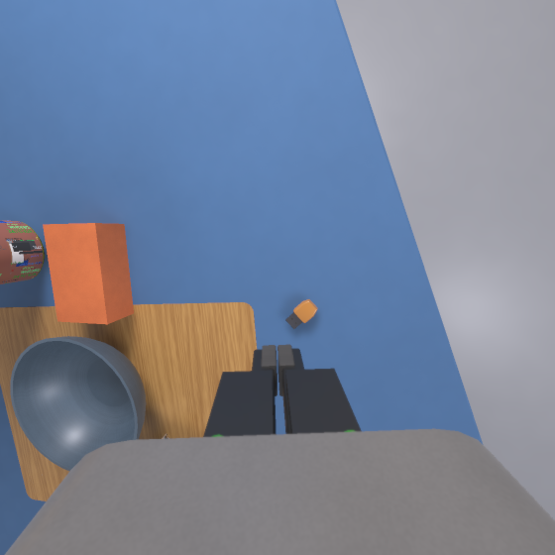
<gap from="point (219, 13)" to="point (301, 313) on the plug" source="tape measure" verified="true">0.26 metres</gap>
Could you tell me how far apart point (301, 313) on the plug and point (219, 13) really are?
0.26 metres.
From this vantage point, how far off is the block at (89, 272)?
Roughly 0.253 metres.
